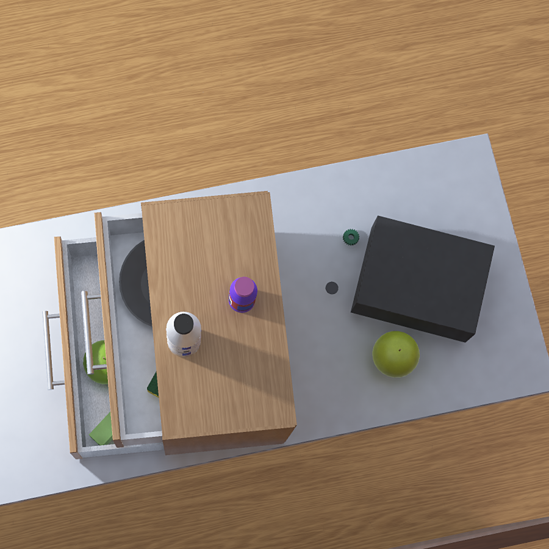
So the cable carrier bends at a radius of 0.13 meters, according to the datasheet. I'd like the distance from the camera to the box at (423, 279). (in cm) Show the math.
Real size: about 22.0 cm
Edge pixels: (362, 263), (483, 294)
Size in the image = sqrt((483 - 362)^2 + (294 - 263)^2) = 125 px
Focal length: about 1280 px
Distance from the camera = focal length * real size / size in the image = 1280 * 22.0 / 125 = 225.3 cm
